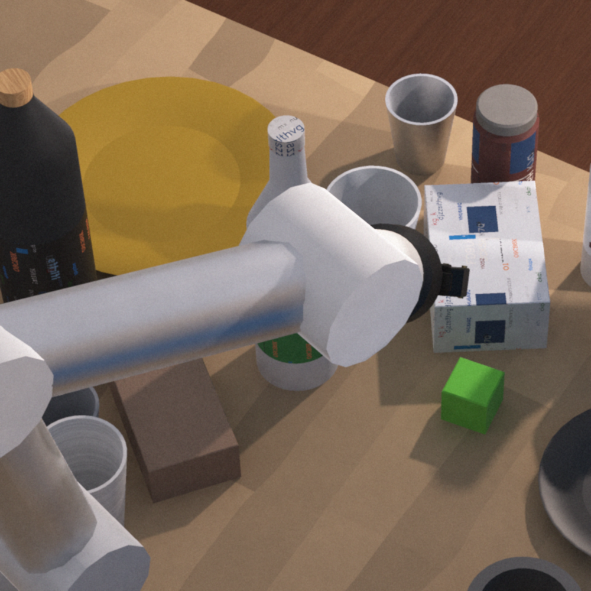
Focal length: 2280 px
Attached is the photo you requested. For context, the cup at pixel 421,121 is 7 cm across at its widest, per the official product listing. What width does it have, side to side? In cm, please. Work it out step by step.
Actual size ≈ 7.0 cm, as given
Answer: 7.0 cm
